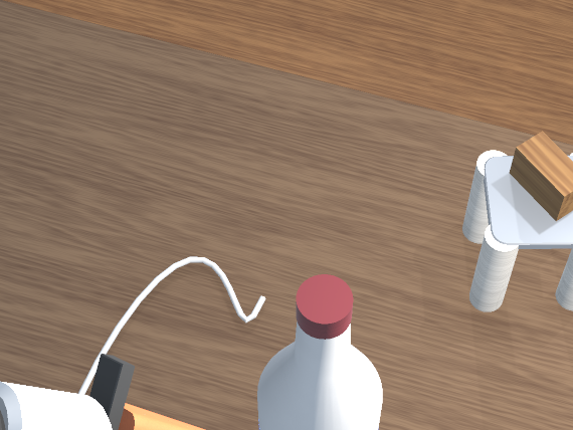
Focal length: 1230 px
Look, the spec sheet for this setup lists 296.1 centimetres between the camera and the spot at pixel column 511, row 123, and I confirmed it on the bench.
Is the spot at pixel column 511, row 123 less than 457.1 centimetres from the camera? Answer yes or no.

yes

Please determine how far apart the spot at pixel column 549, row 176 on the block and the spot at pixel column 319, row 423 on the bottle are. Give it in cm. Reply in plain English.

Straight-line distance, the spot at pixel column 549, row 176 on the block to the spot at pixel column 319, row 423 on the bottle: 42 centimetres.

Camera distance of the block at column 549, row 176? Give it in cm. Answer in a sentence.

Along the camera's viewing axis, the block at column 549, row 176 is 125.3 centimetres out.

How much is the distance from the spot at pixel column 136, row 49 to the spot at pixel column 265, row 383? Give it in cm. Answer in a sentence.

The distance from the spot at pixel column 136, row 49 to the spot at pixel column 265, row 383 is 68.4 centimetres.

